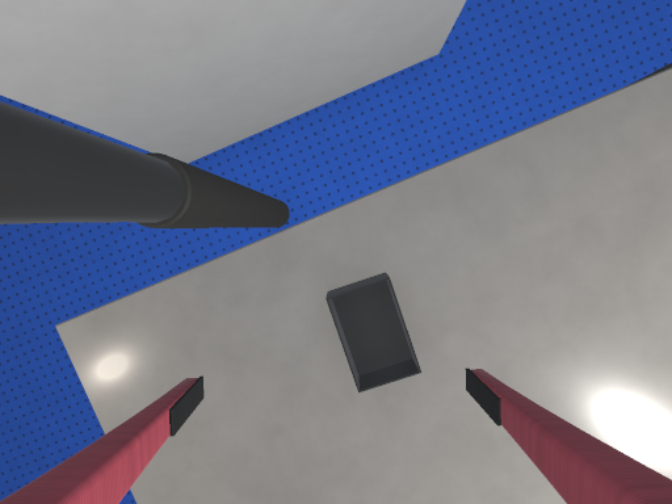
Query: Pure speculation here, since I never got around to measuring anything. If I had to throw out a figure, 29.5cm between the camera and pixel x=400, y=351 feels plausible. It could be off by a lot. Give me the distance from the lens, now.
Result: 46.2cm.
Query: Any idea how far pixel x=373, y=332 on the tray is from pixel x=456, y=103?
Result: 94.3cm.
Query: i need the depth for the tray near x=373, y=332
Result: 46.1cm.
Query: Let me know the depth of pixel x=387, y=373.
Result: 44.4cm.
